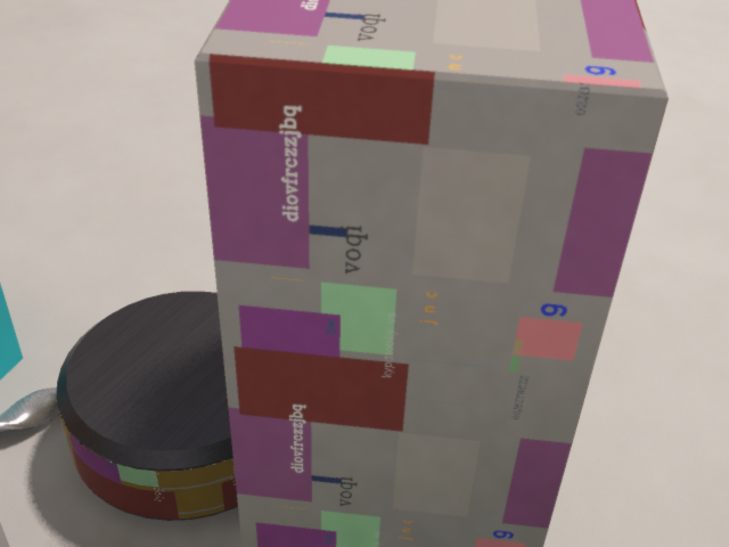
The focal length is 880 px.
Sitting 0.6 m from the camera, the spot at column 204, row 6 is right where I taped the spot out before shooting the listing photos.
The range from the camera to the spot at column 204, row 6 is 0.6 m.
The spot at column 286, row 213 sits 0.126 m from the camera.
